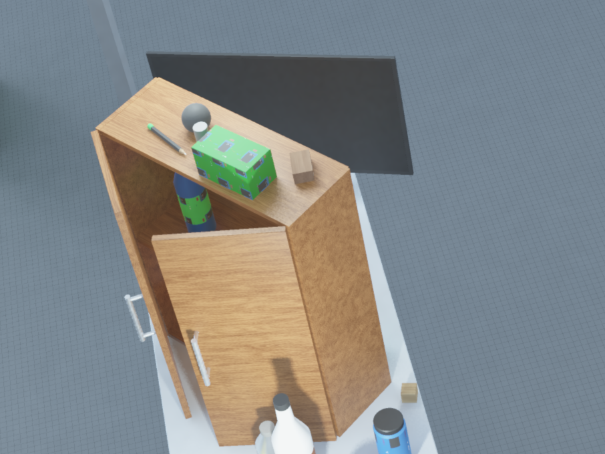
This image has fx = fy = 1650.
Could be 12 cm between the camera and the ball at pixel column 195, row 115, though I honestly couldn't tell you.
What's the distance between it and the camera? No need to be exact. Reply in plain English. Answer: The camera sees the ball at pixel column 195, row 115 at a depth of 310 cm.
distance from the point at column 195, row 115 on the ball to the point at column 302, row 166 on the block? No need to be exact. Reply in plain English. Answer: Taking depth into account, the point at column 195, row 115 on the ball and the point at column 302, row 166 on the block are 25 cm apart.
